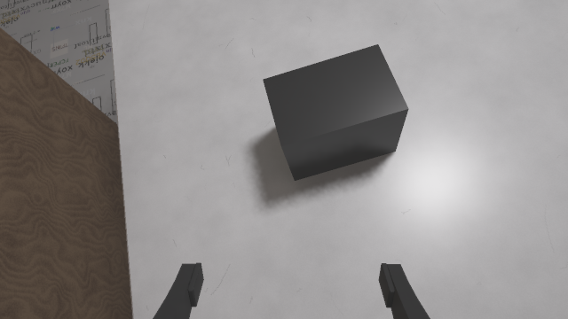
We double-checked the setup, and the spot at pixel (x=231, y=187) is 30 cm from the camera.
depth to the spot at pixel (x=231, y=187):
30 cm
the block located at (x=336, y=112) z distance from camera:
23.6 cm
